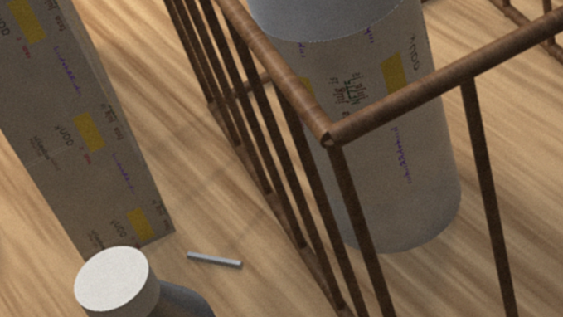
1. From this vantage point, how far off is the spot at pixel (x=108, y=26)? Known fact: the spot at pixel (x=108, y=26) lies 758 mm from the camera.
Along the camera's viewing axis, the spot at pixel (x=108, y=26) is 758 mm out.
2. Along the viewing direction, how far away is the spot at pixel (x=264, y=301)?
Seen from the camera, the spot at pixel (x=264, y=301) lies at a depth of 550 mm.
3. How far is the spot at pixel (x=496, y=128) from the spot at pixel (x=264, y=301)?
Straight-line distance, the spot at pixel (x=496, y=128) to the spot at pixel (x=264, y=301): 165 mm.
